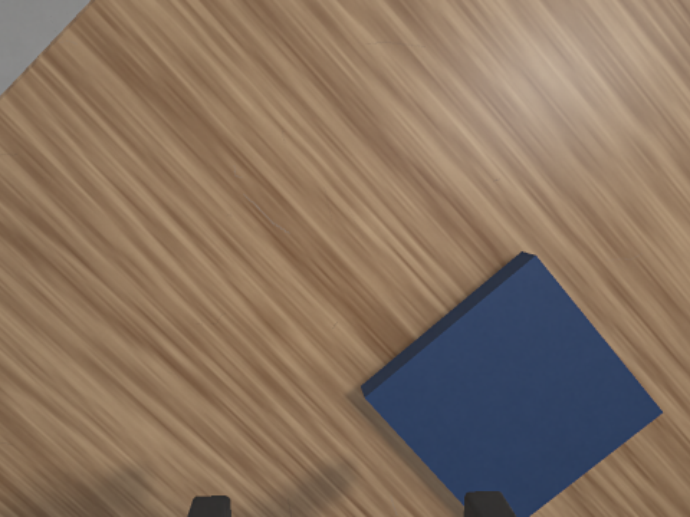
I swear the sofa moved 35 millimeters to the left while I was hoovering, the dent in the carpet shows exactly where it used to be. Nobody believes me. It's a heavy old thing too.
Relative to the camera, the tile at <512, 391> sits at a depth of 150 millimeters.
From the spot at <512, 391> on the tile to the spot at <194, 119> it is 126 millimeters.
